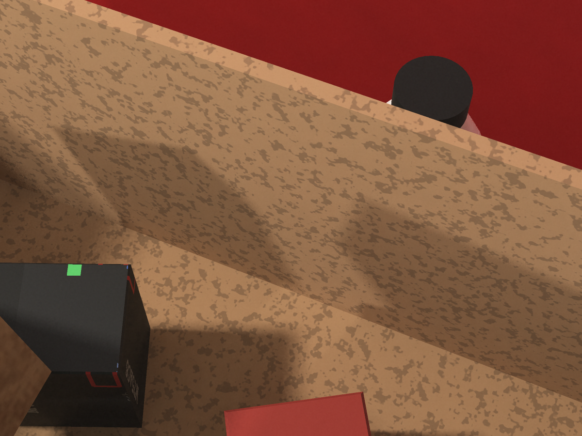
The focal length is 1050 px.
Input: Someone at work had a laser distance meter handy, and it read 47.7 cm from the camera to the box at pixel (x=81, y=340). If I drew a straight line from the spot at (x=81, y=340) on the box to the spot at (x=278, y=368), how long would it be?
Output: Straight line: 12 cm.
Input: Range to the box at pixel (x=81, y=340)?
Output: The answer is 47.7 cm.
